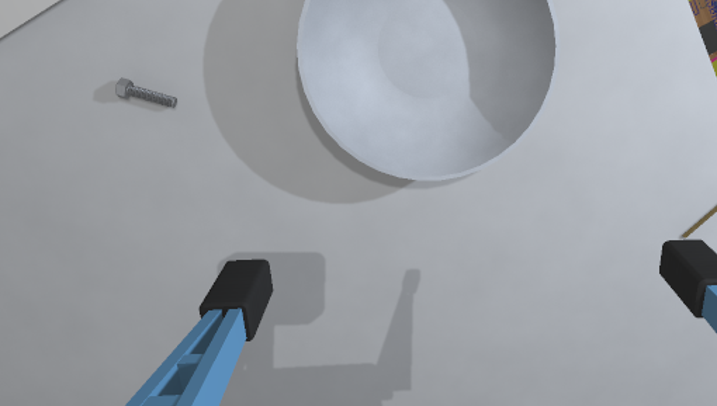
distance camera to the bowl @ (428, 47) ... 39 centimetres
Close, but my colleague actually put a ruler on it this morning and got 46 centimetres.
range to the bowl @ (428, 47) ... 46 centimetres
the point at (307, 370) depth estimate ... 60 centimetres
